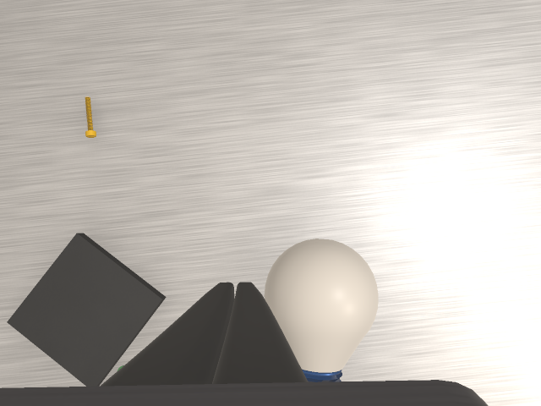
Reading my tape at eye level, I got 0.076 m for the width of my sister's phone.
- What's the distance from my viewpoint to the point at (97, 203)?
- 0.221 m
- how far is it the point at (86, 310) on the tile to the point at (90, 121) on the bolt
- 0.106 m
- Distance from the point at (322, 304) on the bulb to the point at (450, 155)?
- 0.124 m
